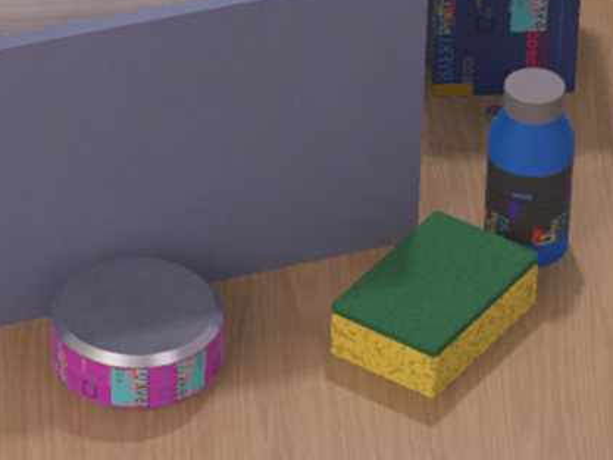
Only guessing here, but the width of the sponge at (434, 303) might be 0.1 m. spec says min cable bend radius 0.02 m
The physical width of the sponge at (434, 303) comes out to 0.07 m.
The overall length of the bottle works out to 0.09 m.
